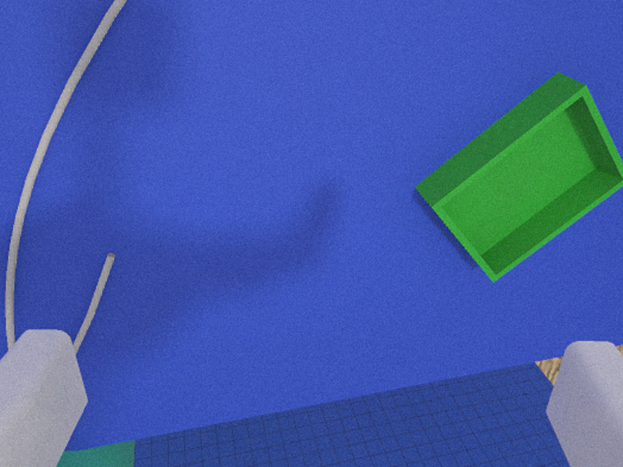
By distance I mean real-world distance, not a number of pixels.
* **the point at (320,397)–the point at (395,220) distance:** 13.8 cm
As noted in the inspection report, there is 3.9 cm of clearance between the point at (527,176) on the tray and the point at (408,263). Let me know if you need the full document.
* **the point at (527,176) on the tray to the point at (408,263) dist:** 3.9 cm
